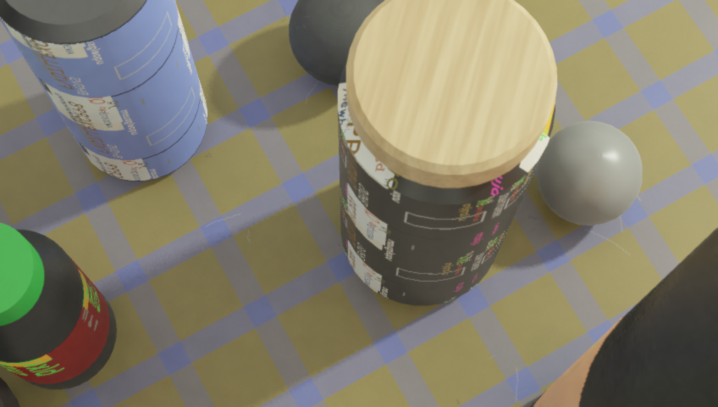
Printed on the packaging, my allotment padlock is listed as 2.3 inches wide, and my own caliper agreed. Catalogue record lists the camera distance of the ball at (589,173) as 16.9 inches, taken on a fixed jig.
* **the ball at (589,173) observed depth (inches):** 16.9
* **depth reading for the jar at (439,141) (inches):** 12.2
